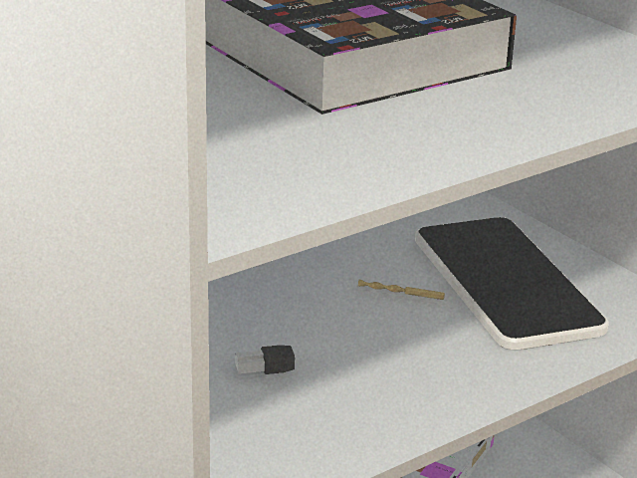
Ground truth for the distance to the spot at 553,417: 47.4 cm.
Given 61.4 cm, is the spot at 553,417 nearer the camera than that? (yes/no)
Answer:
yes
